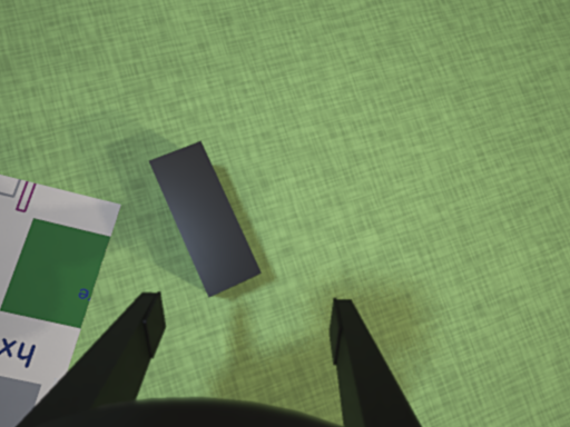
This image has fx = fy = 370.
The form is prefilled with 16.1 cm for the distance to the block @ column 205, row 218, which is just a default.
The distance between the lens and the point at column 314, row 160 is 23.7 cm.
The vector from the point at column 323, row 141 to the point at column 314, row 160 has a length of 1.4 cm.
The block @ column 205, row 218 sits 18.4 cm from the camera.
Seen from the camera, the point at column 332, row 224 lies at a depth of 23 cm.
